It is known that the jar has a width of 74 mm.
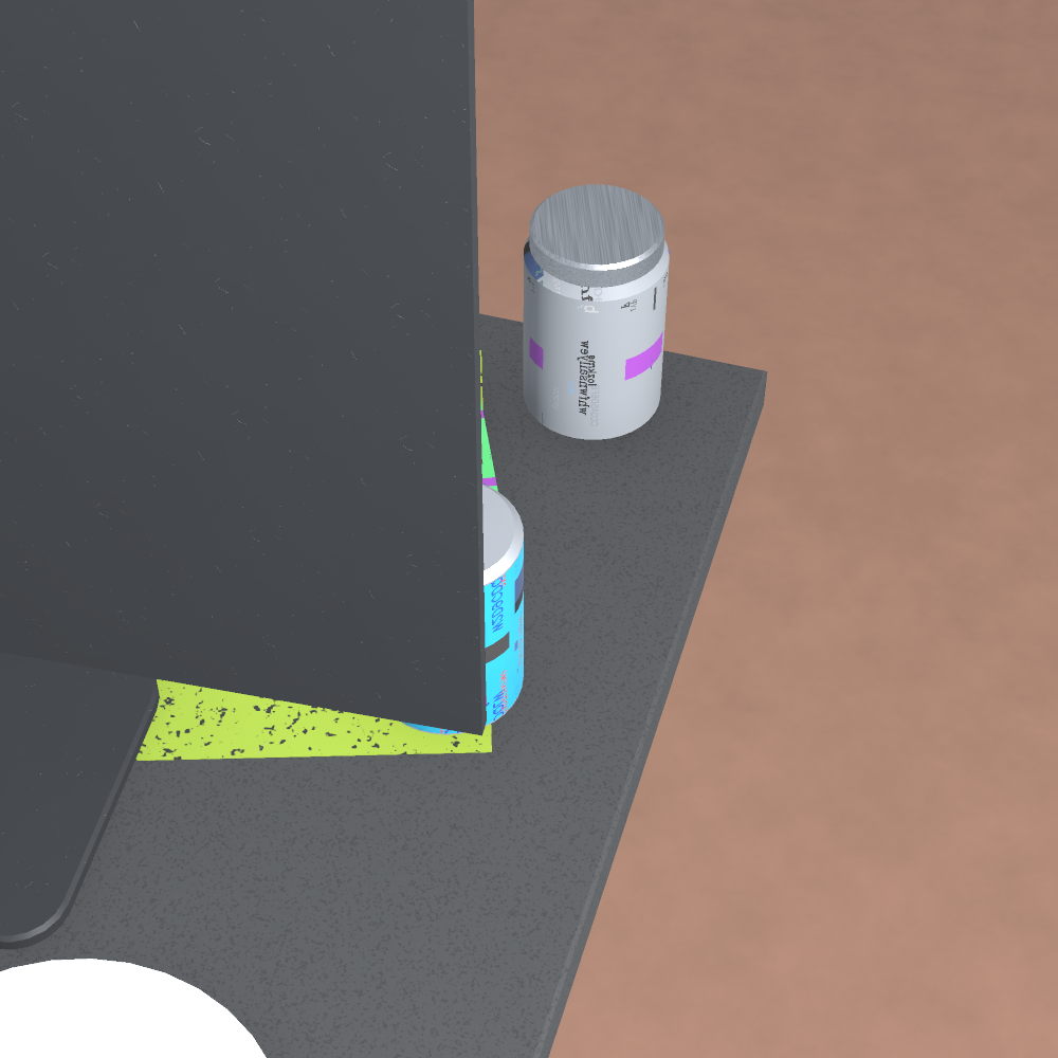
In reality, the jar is 74 mm wide.
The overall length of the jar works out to 138 mm.
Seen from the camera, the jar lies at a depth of 1107 mm.
